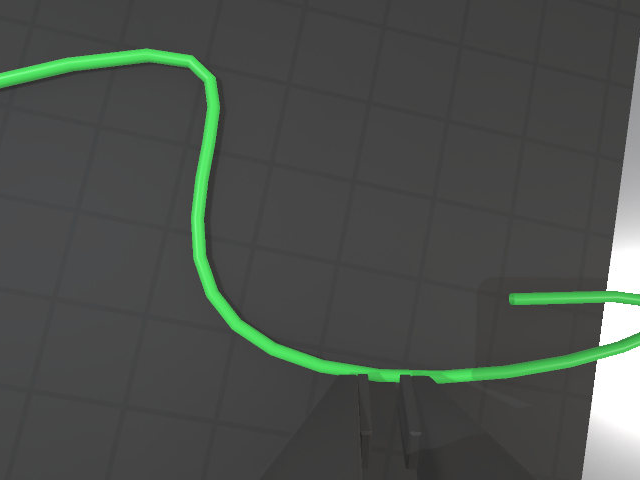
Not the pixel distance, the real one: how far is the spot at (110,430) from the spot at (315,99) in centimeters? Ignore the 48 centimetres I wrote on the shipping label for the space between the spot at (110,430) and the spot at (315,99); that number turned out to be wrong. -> approximately 9.5 cm
